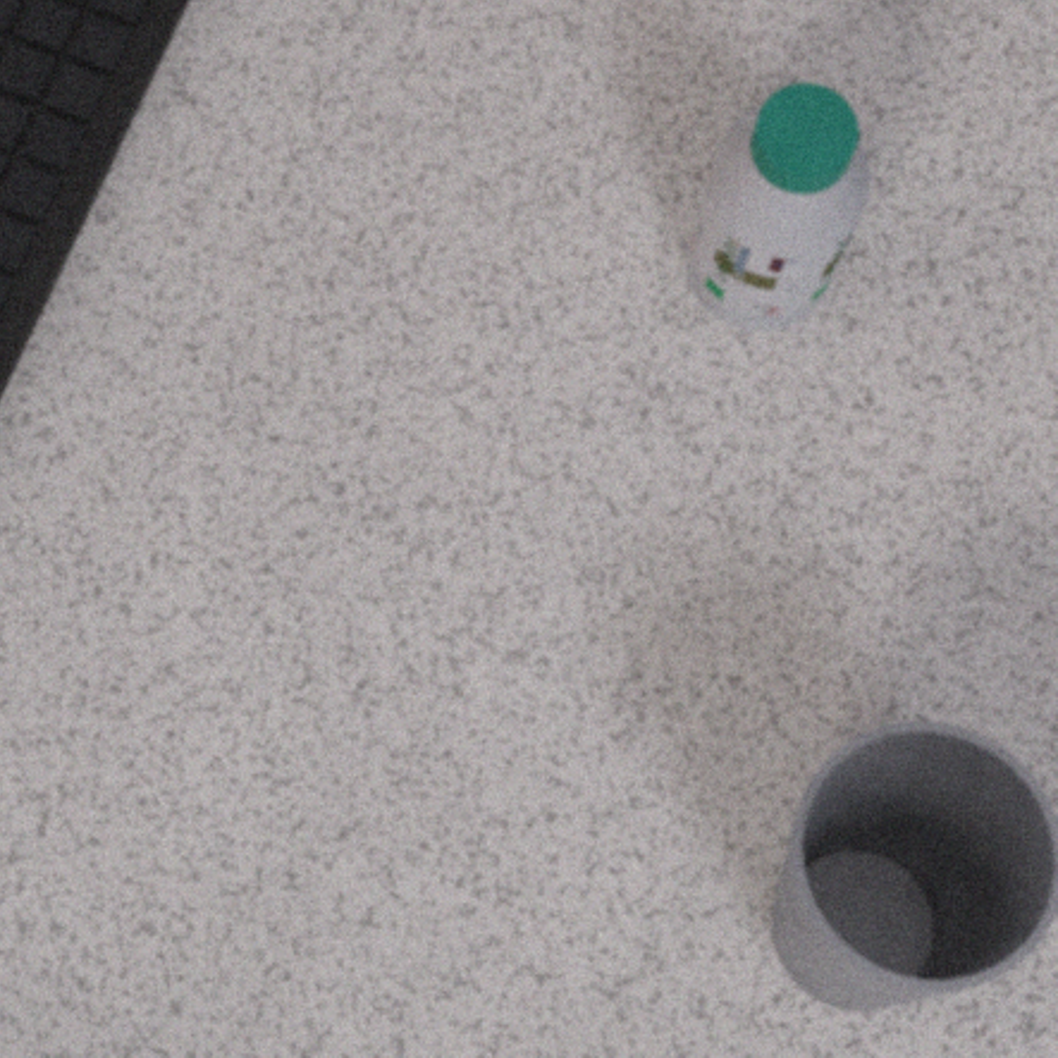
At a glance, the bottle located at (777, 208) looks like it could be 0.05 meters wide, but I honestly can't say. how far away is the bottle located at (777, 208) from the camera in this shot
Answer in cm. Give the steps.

Actual size ≈ 4.5 cm
Endpoints: (708, 183), (850, 230)
Size in pixels = √((850 − 708)² + (230 − 183)²) = 150 px
Focal length ≈ 2960 px
Distance from the camera = focal length × actual size ÷ size in pixels = 2960 × 4.5 ÷ 150 = 88.8 cm
